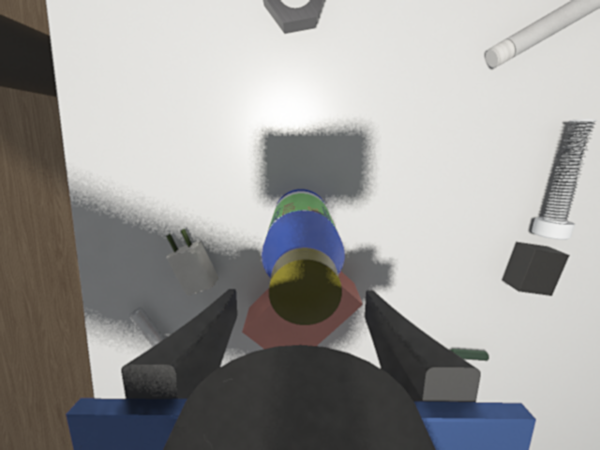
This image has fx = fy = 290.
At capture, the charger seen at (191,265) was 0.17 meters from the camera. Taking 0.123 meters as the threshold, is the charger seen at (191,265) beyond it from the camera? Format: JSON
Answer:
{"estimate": true}
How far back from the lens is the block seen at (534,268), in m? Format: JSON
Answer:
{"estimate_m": 0.172}
